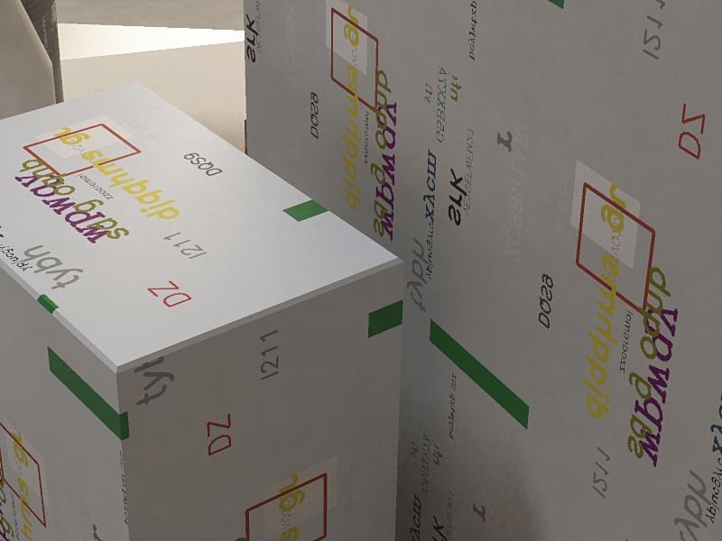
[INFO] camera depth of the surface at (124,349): 10.7 inches.
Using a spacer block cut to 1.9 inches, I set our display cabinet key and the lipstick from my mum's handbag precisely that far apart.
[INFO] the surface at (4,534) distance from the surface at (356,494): 3.1 inches.
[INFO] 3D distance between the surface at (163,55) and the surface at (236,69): 1.5 inches.
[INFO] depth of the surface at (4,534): 13.6 inches.
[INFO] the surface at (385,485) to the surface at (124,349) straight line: 3 inches.
